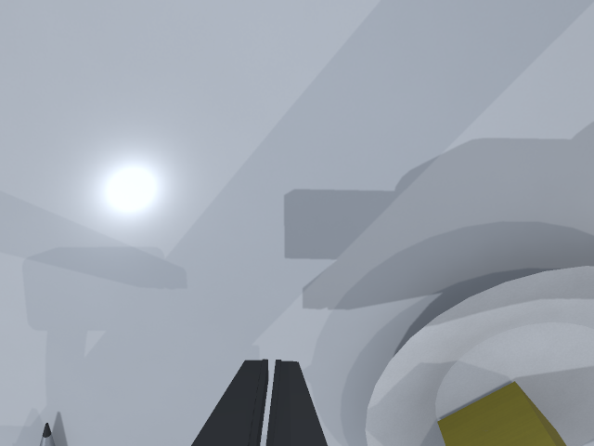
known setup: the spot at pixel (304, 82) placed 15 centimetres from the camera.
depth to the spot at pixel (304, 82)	15 centimetres
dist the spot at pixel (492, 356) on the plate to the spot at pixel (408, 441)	7 centimetres
